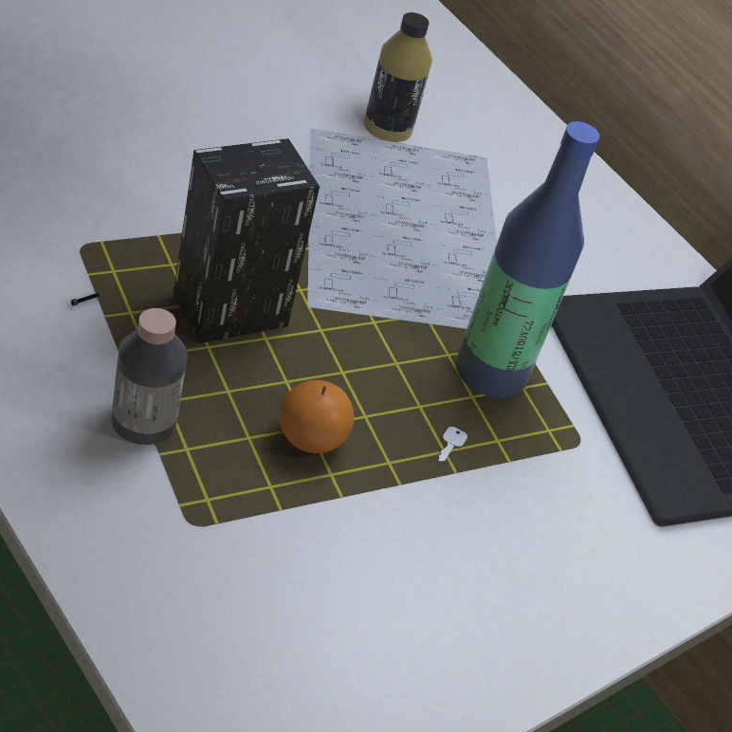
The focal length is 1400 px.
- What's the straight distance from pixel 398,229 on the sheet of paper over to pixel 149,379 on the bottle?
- It comes to 429 mm.
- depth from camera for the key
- Somewhere near 1325 mm.
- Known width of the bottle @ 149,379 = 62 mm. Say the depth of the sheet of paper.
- That's 1674 mm.
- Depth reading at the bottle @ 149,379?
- The depth is 1288 mm.
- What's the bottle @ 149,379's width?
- 62 mm
